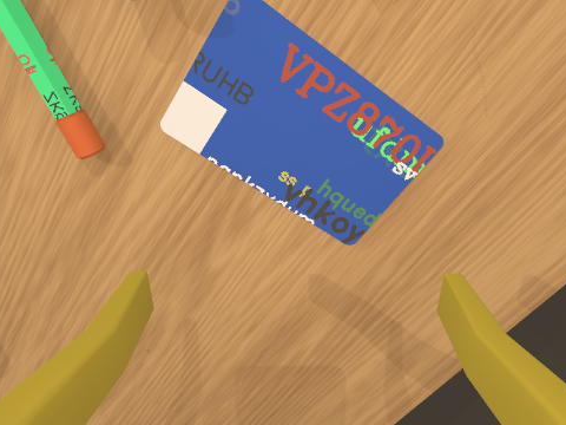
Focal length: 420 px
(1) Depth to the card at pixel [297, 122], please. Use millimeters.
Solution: 146 mm.
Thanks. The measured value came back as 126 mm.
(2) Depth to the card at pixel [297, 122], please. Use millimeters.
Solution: 126 mm.
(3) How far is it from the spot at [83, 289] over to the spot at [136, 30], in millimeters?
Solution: 95 mm.
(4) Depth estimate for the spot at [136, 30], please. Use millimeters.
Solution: 116 mm.
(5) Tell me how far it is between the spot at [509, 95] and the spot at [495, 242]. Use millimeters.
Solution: 50 mm.
